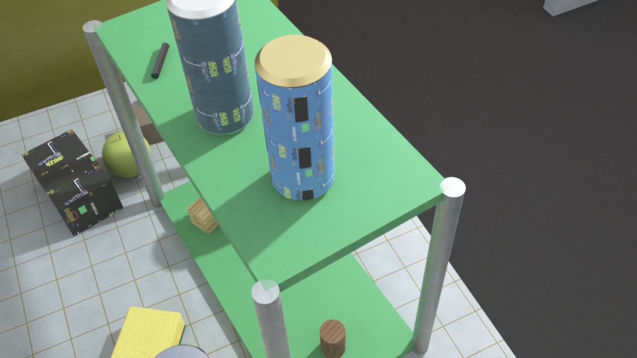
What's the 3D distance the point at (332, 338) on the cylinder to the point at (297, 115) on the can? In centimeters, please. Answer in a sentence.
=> The point at (332, 338) on the cylinder and the point at (297, 115) on the can are 35.9 cm apart.
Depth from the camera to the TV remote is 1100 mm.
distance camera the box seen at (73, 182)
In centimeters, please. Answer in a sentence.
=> The camera is separated from the box seen at (73, 182) by 87 cm.
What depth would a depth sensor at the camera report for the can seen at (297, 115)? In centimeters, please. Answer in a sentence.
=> Seen from the camera, the can seen at (297, 115) lies at a depth of 44.6 cm.
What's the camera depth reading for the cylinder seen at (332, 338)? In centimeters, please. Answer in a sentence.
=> Seen from the camera, the cylinder seen at (332, 338) lies at a depth of 72.5 cm.
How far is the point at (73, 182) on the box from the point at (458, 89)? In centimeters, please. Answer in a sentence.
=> Between the point at (73, 182) on the box and the point at (458, 89), the distance is 156.5 cm.
